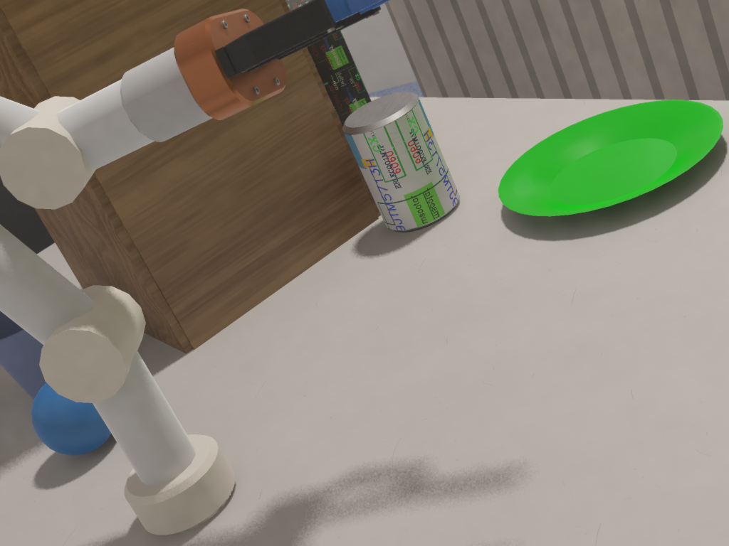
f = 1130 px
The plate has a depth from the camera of 98.6 cm.
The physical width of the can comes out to 7.2 cm.
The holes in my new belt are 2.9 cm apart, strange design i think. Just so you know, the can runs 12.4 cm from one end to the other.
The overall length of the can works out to 12.4 cm.
